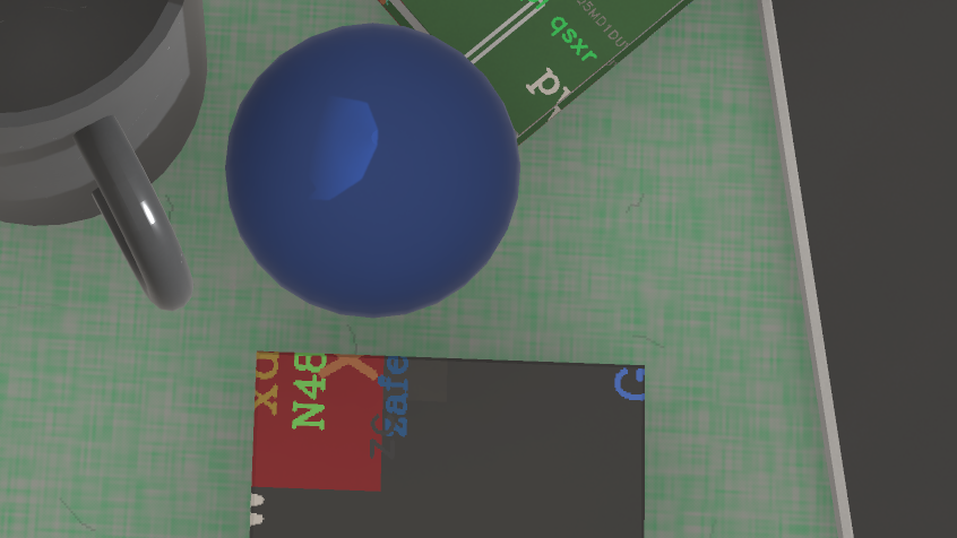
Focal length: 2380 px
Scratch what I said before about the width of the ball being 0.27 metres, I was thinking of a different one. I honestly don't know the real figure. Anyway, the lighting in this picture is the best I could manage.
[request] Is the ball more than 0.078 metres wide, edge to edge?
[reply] No
